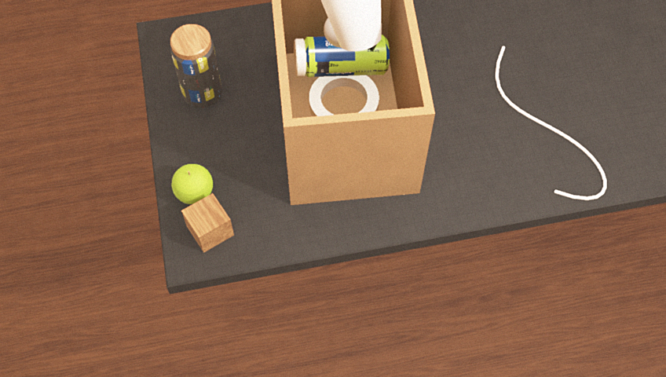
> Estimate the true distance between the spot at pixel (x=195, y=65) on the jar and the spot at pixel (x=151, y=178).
44.3 in
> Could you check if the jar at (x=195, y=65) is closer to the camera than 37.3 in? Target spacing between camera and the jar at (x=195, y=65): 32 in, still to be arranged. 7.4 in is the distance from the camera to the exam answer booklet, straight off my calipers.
No
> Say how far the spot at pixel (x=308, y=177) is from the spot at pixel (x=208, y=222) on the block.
6.2 in
